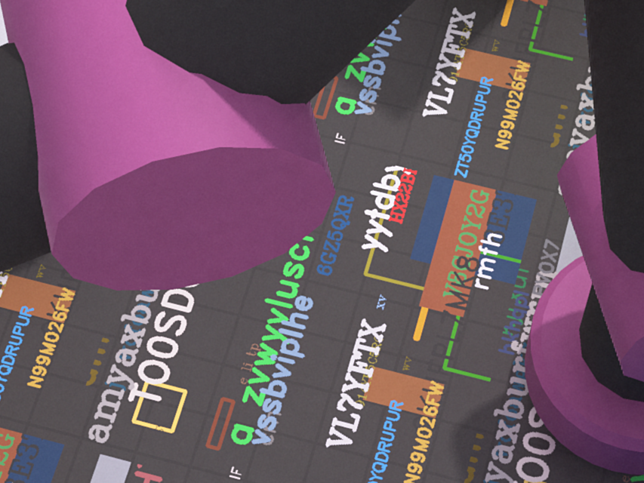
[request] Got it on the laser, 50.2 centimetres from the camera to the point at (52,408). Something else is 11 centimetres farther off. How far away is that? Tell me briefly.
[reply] Going by the figure you gave, it's 61.2 centimetres.
